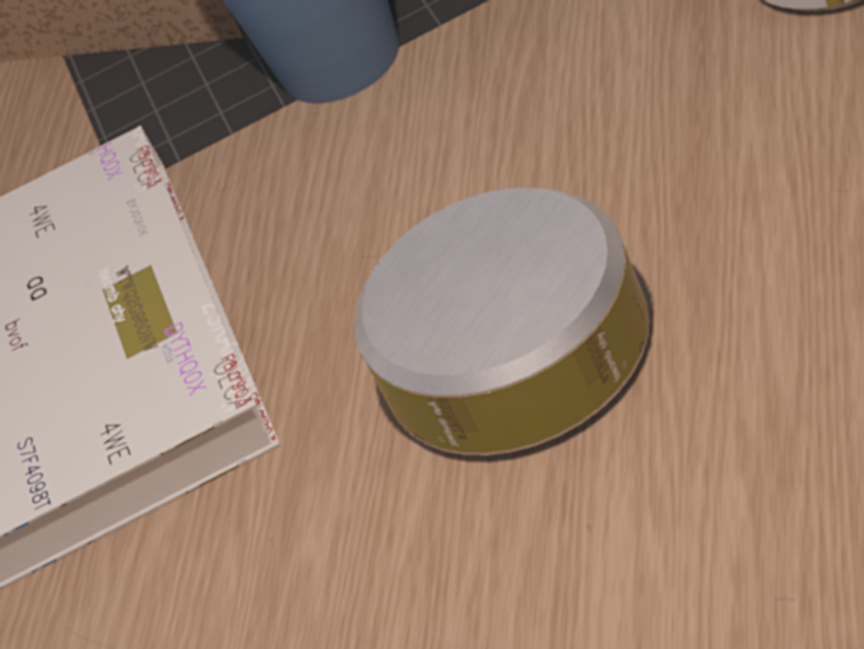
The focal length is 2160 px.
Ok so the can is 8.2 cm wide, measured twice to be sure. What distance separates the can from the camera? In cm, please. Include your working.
Actual size ≈ 8.2 cm (given)
Edge pixels: (377, 384), (628, 258)
Size in pixels = sqrt((628 - 377)^2 + (384 - 258)^2) = 281 px
Depth = focal length * actual size / size in pixels = 2160 * 8.2 / 281 = 63.0 cm
